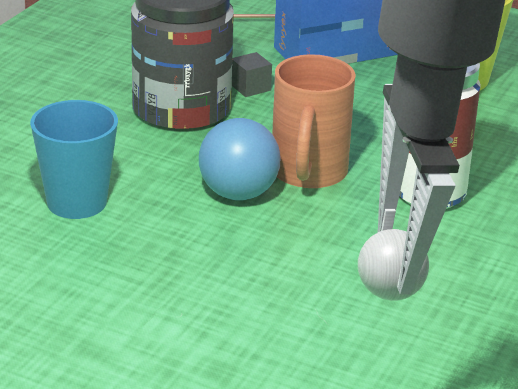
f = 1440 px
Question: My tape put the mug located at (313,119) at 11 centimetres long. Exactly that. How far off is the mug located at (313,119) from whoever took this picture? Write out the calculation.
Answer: Real span: about 11.0 cm (as stated)
Endpoints: (309, 187), (315, 54)
Span in pixels = sqrt((315 - 309)^2 + (187 - 54)^2) = 133 px
Depth = focal length * real span / span in pixels = 1440 * 11.0 / 133 = 119.1 cm
